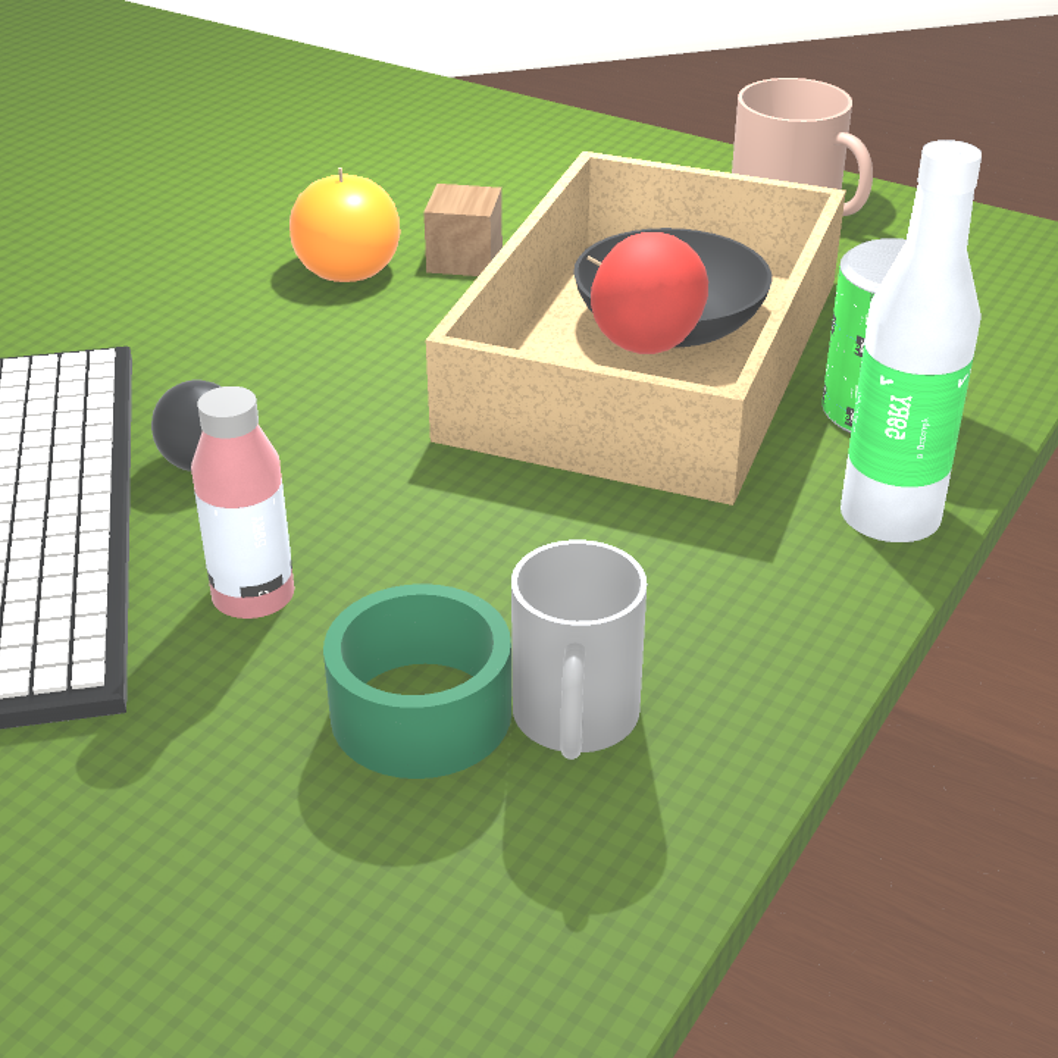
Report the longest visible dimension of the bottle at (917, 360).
About 9.3 in.
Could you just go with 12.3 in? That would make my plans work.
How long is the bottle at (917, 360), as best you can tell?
About 9.3 in.
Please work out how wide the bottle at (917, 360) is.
About 2.3 in.
